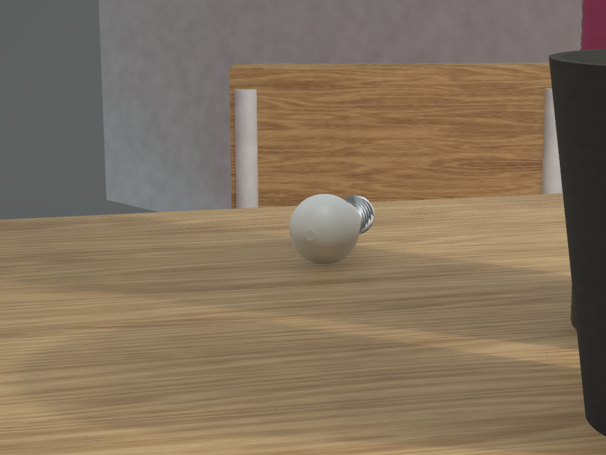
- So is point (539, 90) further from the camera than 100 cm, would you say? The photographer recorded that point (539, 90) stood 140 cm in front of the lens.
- yes
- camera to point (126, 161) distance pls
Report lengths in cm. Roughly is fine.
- about 478 cm
